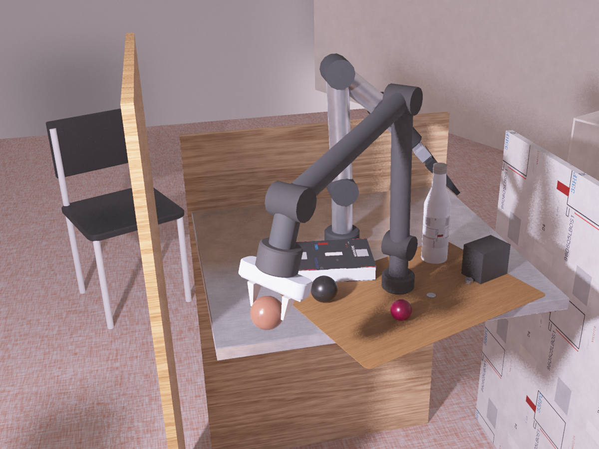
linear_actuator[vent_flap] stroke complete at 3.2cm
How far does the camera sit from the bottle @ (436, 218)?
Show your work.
Actual size ≈ 5.8 cm
Edge pixels: (424, 212), (450, 214)
Size in pixels = sqrt((450 - 424)^2 + (214 - 212)^2) = 26 px
Focal length ≈ 690 px
Distance = focal length * actual size / size in pixels = 690 * 5.8 / 26 = 153.9 cm
